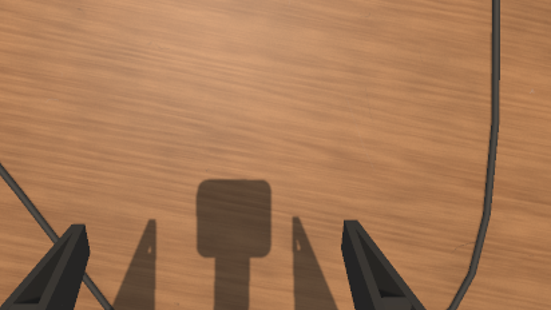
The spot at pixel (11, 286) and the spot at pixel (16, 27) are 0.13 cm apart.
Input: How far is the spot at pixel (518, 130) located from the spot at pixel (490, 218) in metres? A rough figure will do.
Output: approximately 0.05 m
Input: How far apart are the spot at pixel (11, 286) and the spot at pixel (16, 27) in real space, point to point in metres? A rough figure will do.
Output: That 0.13 cm doesn't fit this picture. I'd estimate 0.13 m.
